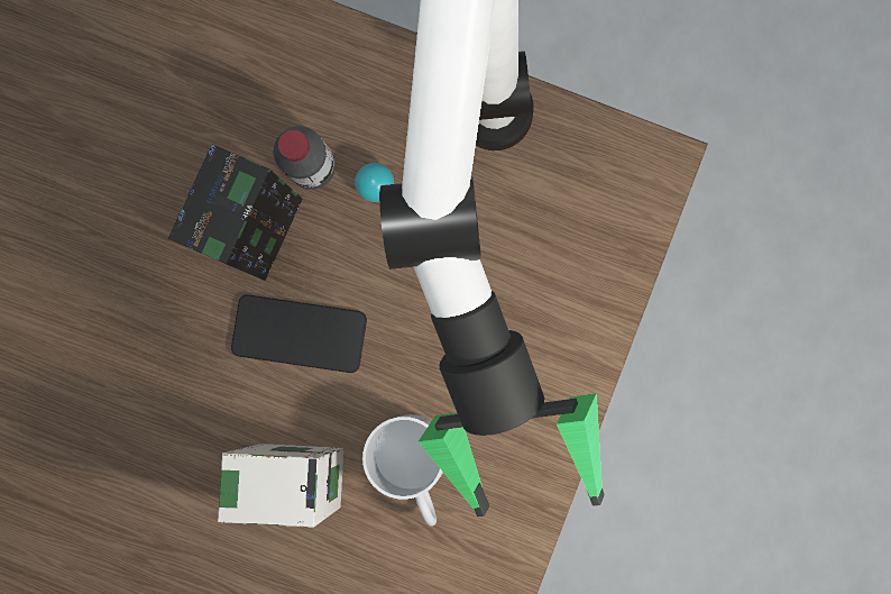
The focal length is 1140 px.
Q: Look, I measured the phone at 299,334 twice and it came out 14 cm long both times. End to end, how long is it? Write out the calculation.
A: Real size ≈ 14.0 cm (given)
Answer: 14.0 cm
